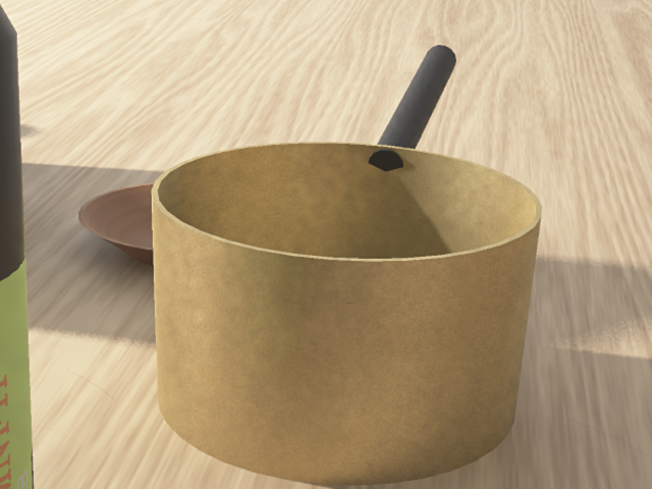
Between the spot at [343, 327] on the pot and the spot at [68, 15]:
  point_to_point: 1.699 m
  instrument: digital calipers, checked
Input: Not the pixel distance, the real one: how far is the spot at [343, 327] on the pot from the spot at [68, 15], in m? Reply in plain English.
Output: A string stretched from the spot at [343, 327] on the pot to the spot at [68, 15] would measure 1.699 m.
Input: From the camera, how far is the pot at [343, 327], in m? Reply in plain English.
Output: The z-distance from the camera to the pot at [343, 327] is 0.793 m.
